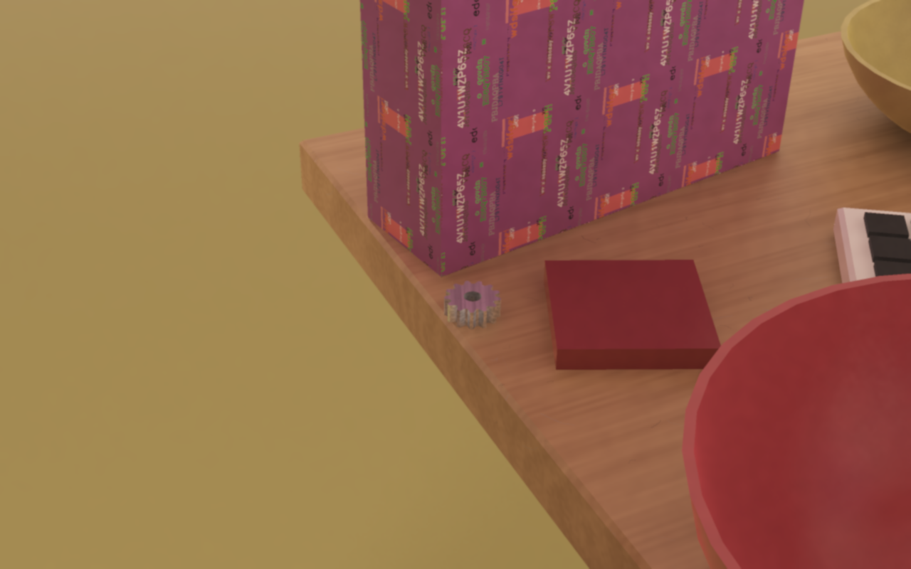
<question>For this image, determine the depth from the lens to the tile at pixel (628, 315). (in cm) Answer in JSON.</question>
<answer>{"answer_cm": 48.3}</answer>
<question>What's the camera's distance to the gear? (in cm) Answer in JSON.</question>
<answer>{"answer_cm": 49.1}</answer>
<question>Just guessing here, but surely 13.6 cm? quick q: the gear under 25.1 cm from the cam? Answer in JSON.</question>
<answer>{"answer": false}</answer>
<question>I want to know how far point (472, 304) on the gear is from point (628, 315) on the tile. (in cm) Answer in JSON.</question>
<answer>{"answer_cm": 6}</answer>
